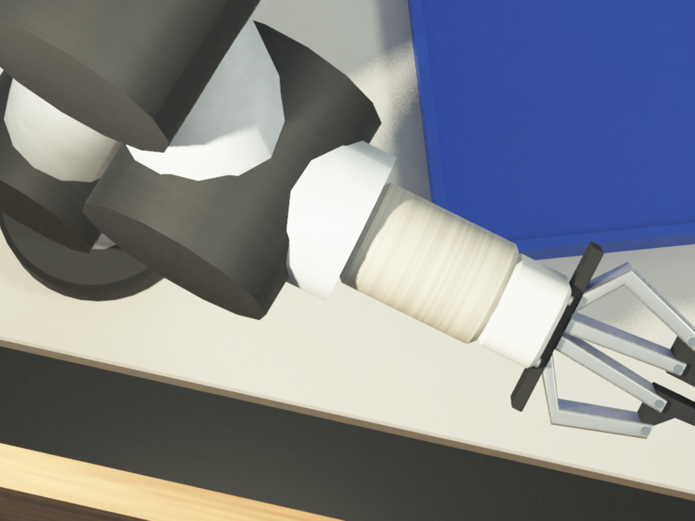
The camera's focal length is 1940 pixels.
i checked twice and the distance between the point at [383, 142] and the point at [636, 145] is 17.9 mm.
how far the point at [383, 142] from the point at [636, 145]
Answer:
About 17.9 cm, going by the photo. Is 17.9 mm a typo?
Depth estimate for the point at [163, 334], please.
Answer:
133 cm
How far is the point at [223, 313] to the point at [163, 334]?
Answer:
4.4 cm
